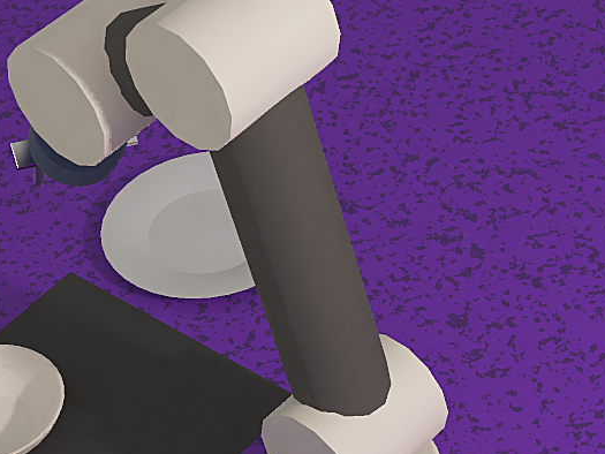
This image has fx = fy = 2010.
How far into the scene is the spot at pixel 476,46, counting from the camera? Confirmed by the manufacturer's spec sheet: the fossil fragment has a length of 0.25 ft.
6.8 ft

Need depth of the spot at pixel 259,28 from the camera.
4.5 ft

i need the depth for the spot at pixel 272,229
4.8 ft

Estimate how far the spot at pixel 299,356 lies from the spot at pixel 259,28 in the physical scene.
0.9 ft

